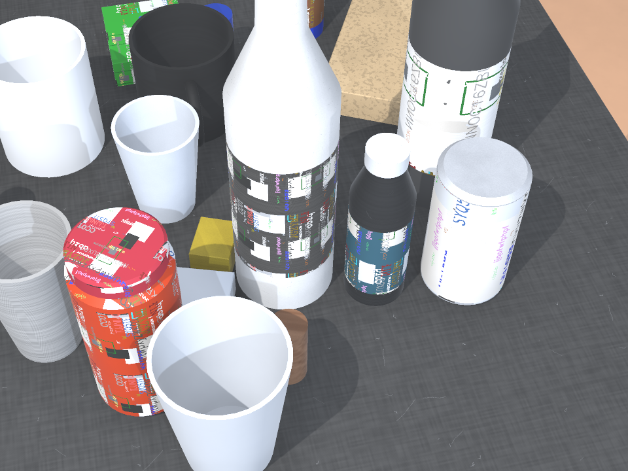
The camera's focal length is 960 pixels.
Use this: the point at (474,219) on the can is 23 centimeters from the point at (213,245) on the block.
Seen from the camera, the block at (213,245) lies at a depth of 82.6 centimeters.
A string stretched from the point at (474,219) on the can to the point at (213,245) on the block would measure 23 centimeters.
